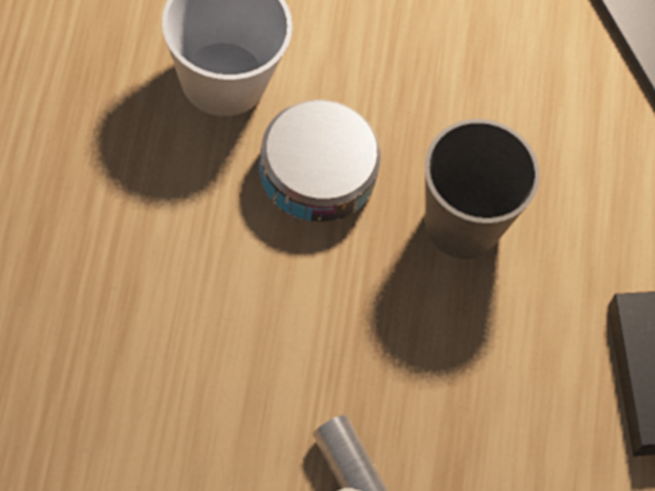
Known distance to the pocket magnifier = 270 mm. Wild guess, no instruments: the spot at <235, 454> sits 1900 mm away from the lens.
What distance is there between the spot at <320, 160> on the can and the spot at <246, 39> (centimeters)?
I'd say 12.2 centimeters.
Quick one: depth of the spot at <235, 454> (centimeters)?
Around 118.8 centimeters.
